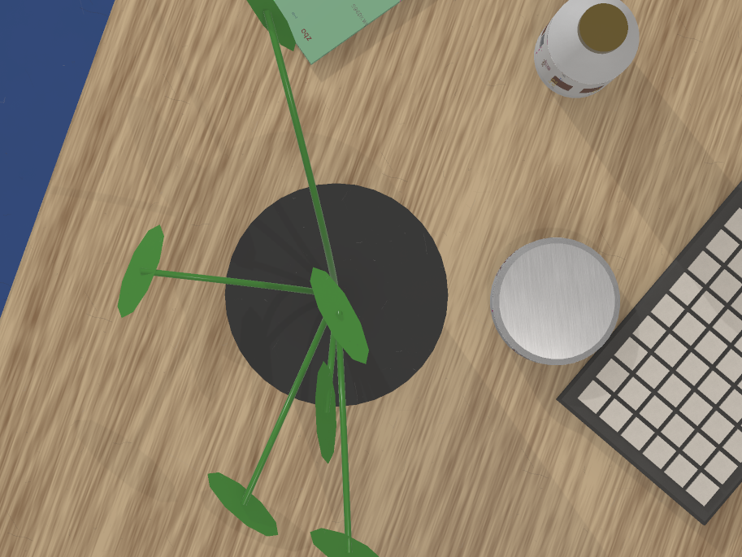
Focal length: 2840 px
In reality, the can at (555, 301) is 0.09 meters wide.
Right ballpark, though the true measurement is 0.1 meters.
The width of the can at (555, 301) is 0.1 meters.
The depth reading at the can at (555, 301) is 2.2 meters.
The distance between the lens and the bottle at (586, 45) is 2.04 meters.
